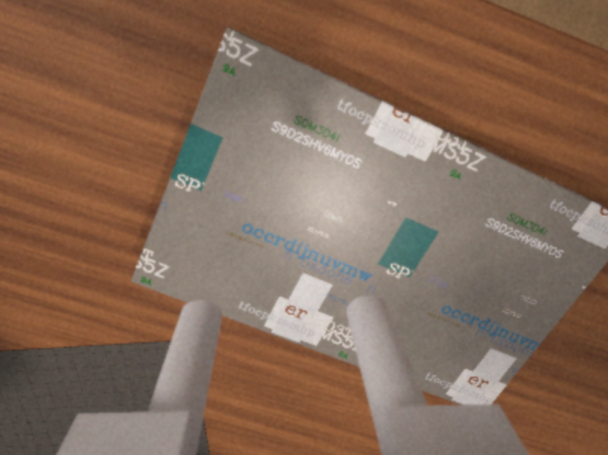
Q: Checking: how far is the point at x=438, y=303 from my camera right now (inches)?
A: 9.9 in.
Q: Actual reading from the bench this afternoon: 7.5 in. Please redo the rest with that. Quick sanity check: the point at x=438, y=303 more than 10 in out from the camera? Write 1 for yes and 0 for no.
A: 0
